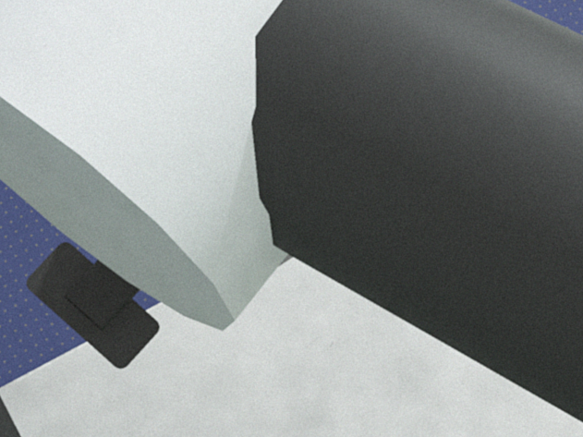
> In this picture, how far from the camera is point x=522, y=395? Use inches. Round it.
36 inches.
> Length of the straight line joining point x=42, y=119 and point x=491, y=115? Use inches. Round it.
4 inches.
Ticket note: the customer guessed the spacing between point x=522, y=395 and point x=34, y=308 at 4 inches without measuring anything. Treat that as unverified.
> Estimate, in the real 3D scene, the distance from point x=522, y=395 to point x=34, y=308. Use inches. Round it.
30 inches.
